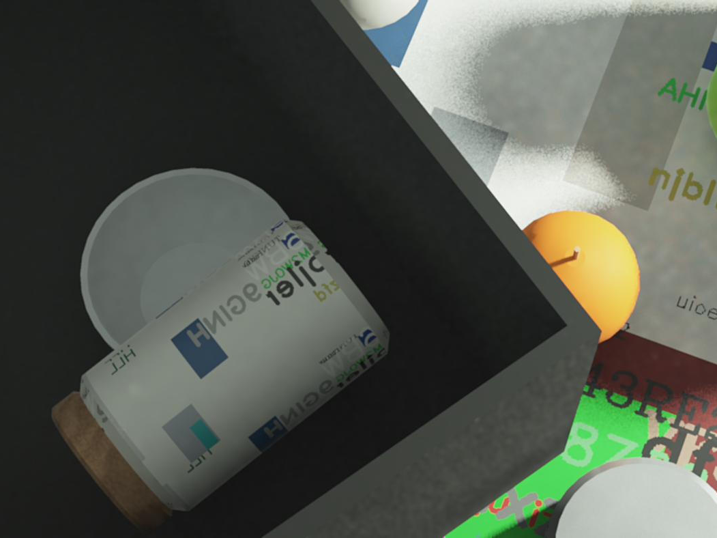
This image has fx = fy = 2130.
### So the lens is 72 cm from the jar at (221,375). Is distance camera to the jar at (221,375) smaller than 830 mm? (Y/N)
Y

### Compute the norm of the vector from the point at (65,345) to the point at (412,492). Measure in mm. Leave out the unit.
185

